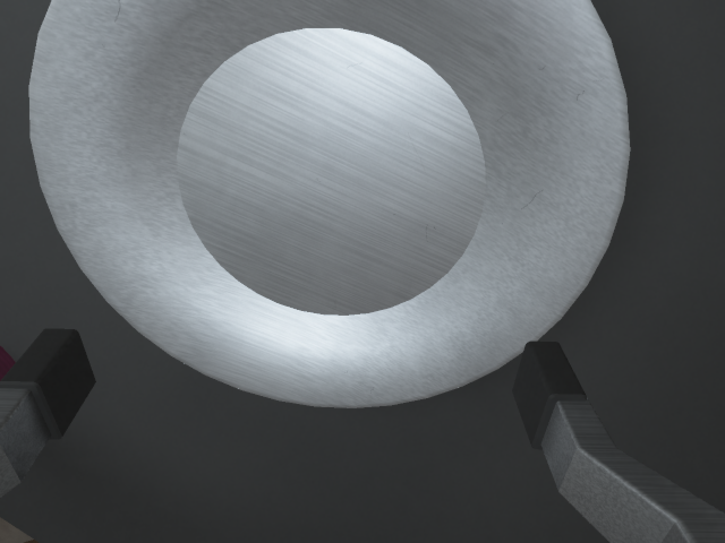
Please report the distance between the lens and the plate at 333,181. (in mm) The distance between the lens and the plate at 333,181 is 222 millimeters.
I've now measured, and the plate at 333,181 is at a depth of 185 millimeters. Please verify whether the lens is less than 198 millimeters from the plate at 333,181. Yes
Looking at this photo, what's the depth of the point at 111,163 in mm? Relative to the camera, the point at 111,163 sits at a depth of 178 millimeters.
